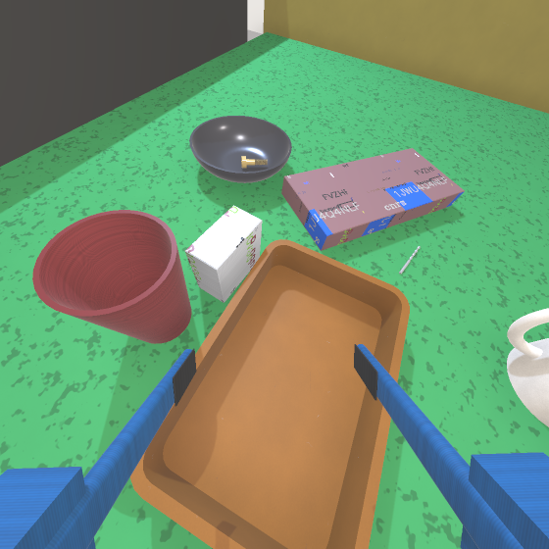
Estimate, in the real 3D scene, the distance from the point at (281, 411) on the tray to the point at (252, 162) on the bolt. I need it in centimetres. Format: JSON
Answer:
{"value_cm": 30.8}
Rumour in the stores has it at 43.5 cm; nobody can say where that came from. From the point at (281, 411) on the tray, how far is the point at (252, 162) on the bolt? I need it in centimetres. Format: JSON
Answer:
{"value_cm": 30.8}
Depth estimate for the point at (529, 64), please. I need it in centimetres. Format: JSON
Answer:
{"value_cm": 52.1}
